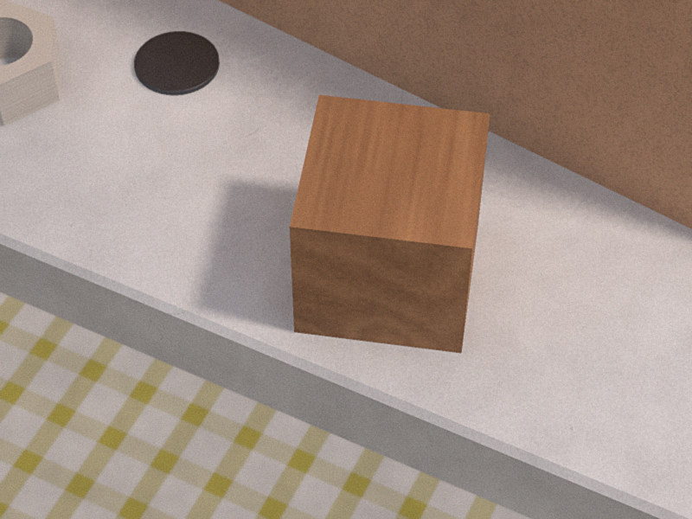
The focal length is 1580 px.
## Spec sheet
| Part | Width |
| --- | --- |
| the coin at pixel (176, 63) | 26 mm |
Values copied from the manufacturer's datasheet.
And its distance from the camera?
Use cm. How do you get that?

Actual size = 2.6 cm (given)
Opposite edges: (134, 63), (219, 63)
Apparent size = 219 - 134 = 85 px
Depth = focal length × actual size / apparent size = 1580 × 2.6 / 85 = 48.3 cm
